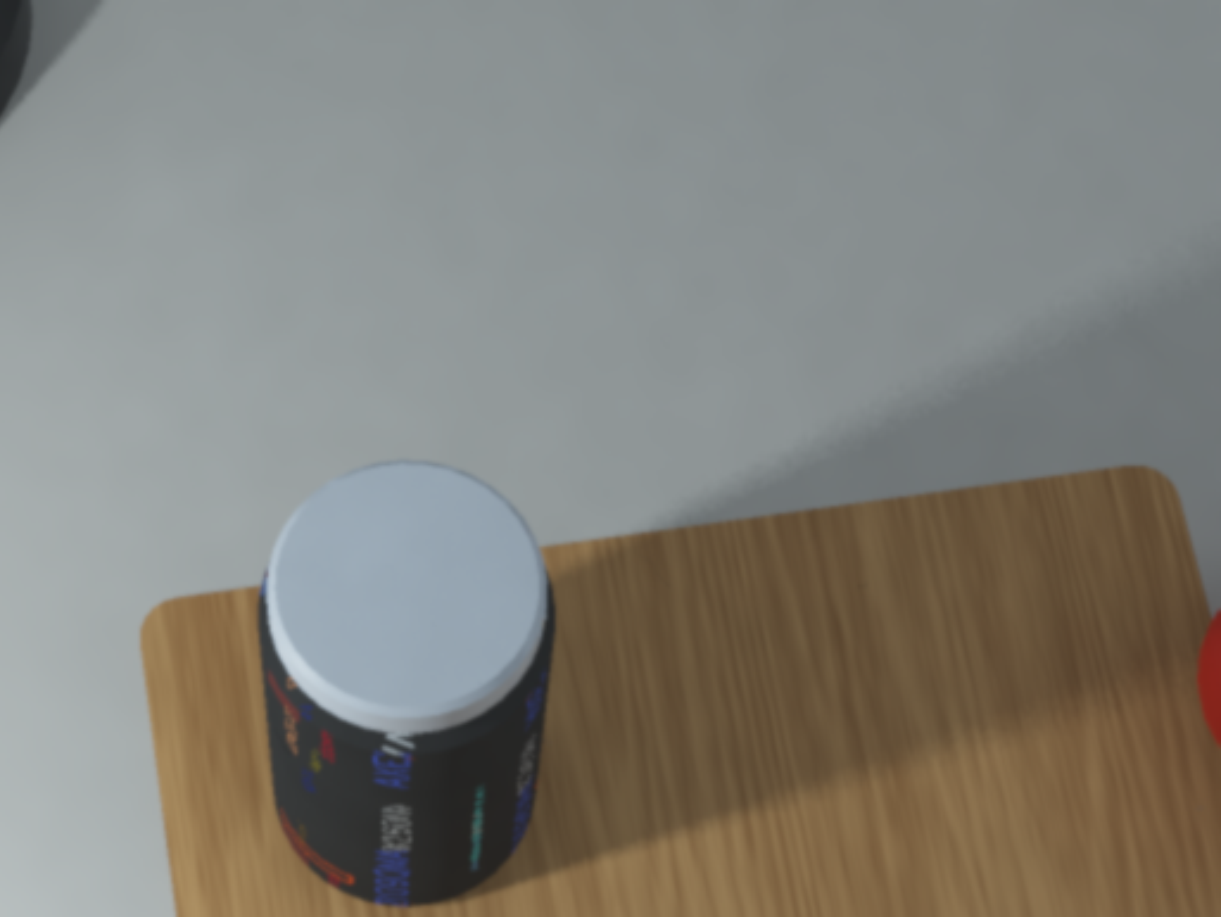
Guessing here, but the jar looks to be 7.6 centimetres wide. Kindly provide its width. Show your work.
Distance ≈ 87.0 cm
Edges: (264, 684), (547, 684)
Apparent size = 547 − 264 = 283 px
Focal length ≈ 3420 px
Physical size = distance × apparent size / focal length = 87.0 × 283 / 3420 = 7.2 cm
